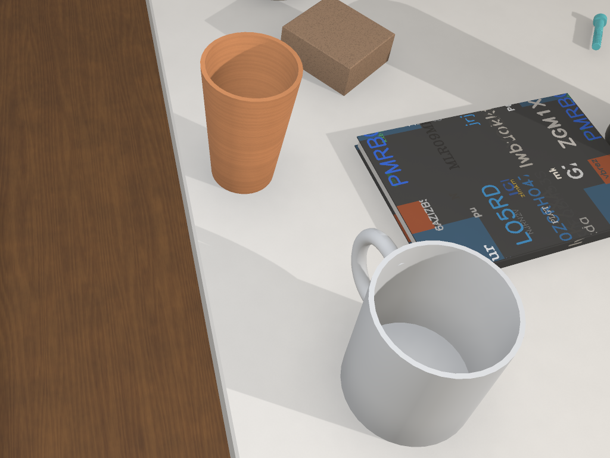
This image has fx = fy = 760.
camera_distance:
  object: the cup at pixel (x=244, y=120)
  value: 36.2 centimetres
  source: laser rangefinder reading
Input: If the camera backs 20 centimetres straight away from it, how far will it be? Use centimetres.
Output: 56.2 centimetres
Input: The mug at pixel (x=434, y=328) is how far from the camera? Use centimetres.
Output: 37.2 centimetres
